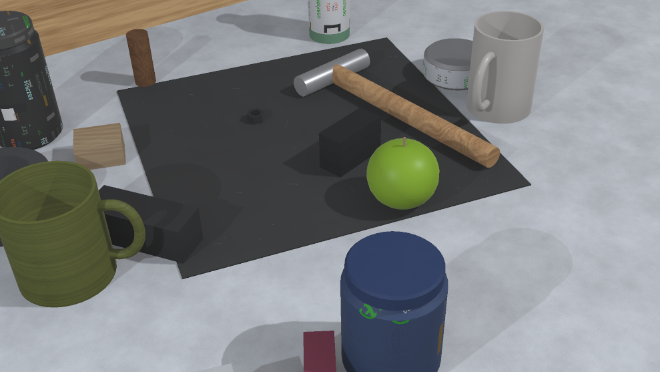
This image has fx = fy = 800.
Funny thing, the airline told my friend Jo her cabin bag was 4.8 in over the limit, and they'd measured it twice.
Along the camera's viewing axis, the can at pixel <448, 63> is 39.7 in out.
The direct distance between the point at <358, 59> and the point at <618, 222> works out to 16 in.
